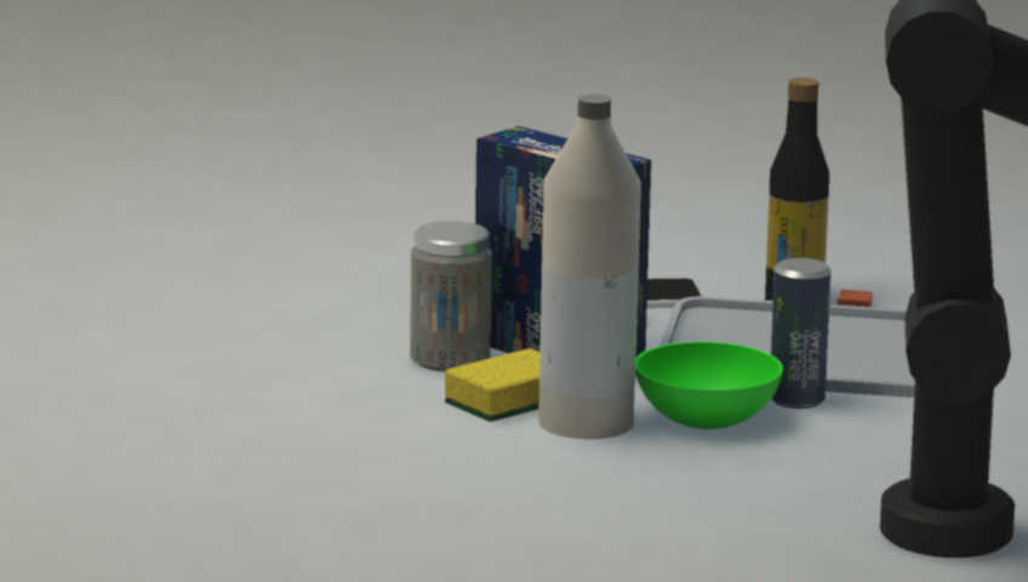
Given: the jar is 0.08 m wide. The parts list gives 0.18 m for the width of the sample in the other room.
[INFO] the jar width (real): 0.08 m
